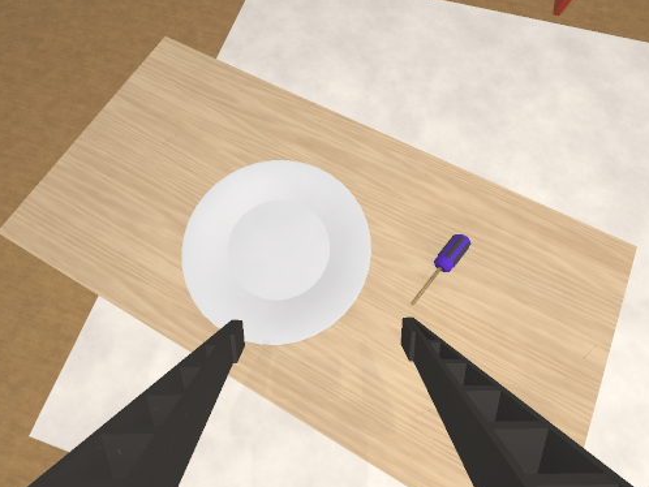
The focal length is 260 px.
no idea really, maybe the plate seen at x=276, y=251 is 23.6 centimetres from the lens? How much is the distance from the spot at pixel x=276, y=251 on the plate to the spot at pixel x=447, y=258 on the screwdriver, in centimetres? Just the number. 18.1
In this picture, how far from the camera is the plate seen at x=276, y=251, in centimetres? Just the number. 28.5
